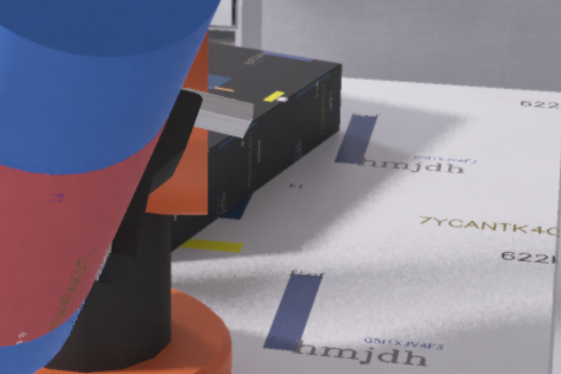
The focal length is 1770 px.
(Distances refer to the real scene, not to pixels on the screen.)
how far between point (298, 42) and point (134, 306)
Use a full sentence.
The vector from point (298, 42) to point (134, 306) has a length of 3268 millimetres.
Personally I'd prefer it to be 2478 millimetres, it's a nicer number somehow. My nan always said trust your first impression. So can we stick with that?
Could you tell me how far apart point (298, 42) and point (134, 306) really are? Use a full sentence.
The distance from point (298, 42) to point (134, 306) is 3268 millimetres.
